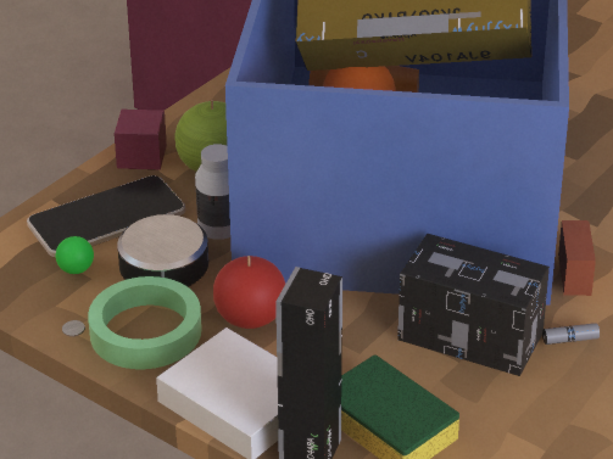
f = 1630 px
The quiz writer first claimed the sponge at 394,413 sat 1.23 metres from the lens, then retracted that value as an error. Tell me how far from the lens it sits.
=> 1.36 metres
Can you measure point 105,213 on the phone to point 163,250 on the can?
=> 0.12 metres
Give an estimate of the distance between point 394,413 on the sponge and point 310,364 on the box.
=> 0.12 metres
